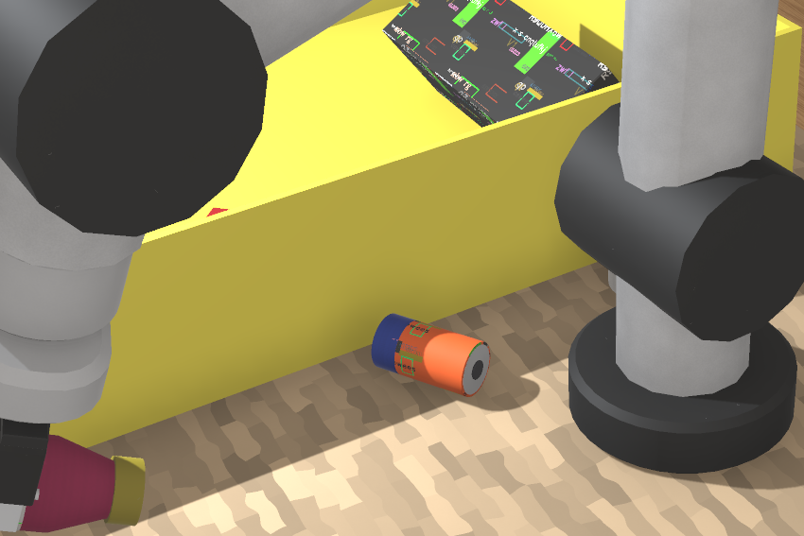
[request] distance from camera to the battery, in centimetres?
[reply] 98.8 centimetres
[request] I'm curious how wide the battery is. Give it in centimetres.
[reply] 3.2 centimetres
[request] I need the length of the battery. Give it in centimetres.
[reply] 6.7 centimetres
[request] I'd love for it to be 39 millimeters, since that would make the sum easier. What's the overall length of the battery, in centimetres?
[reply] 6.7 centimetres
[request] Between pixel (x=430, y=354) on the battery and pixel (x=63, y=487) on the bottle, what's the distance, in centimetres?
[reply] 29.7 centimetres
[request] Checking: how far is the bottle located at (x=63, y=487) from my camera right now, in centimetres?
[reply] 74.7 centimetres
